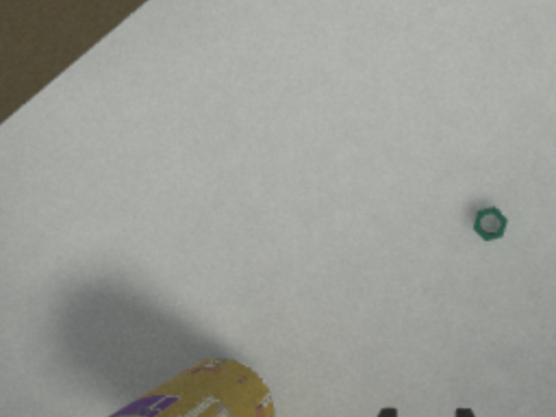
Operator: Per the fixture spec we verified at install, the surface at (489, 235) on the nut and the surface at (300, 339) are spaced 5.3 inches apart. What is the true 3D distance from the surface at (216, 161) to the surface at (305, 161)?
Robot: 2.3 inches.
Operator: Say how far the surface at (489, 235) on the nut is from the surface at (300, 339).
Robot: 5.3 inches.
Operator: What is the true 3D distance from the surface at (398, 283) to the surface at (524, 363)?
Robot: 3.5 inches.
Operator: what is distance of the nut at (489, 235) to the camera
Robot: 14.3 inches.
